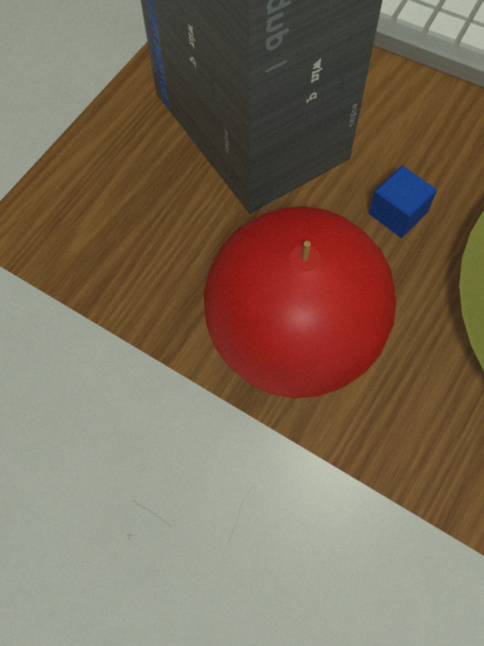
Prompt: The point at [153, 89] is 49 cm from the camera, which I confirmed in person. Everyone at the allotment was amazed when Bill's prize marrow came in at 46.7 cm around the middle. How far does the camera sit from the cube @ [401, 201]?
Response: about 41.7 cm

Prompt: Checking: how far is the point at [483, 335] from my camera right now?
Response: about 38.3 cm

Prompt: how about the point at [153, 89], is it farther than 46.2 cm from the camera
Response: yes

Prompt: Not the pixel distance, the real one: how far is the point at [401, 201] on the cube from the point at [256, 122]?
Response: about 10.4 cm

